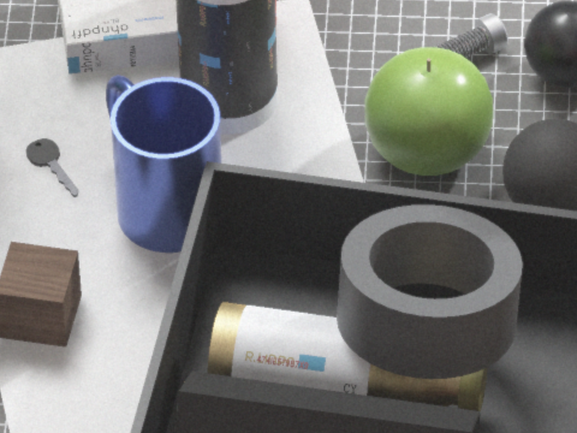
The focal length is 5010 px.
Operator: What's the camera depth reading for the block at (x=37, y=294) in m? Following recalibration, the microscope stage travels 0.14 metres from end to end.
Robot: Roughly 3.09 metres from the viewpoint.
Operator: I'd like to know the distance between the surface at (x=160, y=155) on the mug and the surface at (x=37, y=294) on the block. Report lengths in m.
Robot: I get 0.11 metres.
